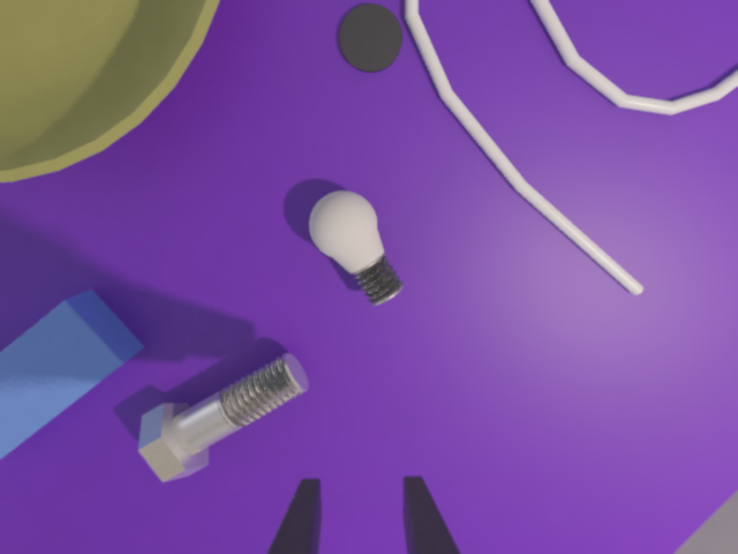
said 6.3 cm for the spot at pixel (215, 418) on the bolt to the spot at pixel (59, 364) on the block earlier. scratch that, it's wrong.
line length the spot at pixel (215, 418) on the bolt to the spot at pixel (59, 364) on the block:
5.6 cm.
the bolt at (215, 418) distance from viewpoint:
16.8 cm.
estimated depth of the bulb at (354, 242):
15.5 cm.
